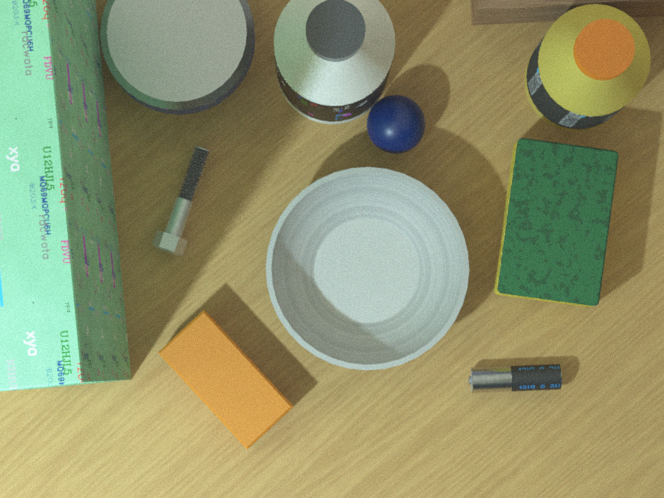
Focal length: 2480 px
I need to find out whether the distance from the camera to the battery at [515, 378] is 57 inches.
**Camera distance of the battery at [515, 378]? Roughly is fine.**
Somewhere near 54 inches.

